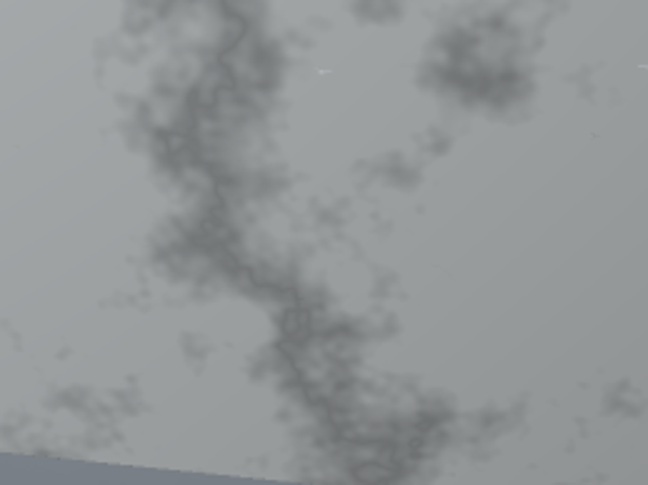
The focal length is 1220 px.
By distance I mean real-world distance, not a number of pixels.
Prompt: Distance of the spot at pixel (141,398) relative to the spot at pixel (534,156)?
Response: approx. 167 millimetres

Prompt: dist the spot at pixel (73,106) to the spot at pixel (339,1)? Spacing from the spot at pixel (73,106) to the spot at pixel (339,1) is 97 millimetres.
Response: 97 millimetres

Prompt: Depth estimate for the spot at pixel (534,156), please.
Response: approx. 404 millimetres

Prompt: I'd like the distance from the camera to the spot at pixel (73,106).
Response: approx. 409 millimetres

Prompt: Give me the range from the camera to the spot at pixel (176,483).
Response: approx. 1741 millimetres

